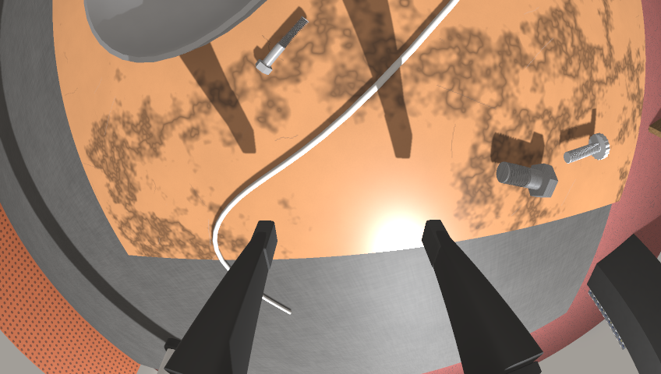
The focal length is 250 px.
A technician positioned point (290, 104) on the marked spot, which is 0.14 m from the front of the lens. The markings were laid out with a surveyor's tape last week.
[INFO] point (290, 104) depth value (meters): 0.14
